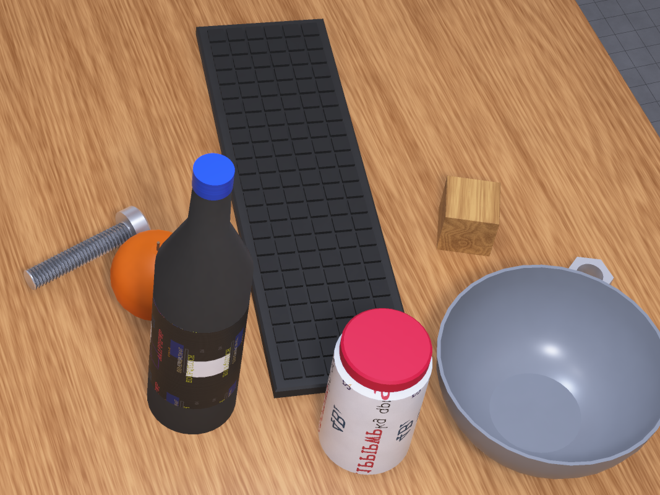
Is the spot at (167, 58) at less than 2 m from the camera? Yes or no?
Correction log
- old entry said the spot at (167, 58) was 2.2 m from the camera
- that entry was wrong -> Yes
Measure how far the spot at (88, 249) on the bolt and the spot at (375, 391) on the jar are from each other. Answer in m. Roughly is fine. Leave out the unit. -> 0.3
